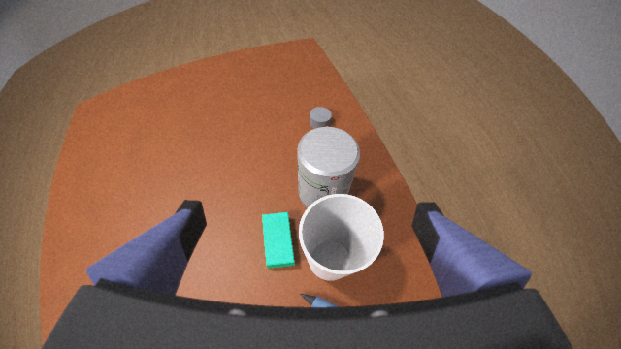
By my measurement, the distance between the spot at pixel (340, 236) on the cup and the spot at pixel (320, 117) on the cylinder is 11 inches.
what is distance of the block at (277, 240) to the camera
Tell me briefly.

Depth: 17 inches.

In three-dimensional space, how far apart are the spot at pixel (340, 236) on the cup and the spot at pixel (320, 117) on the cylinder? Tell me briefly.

11 inches

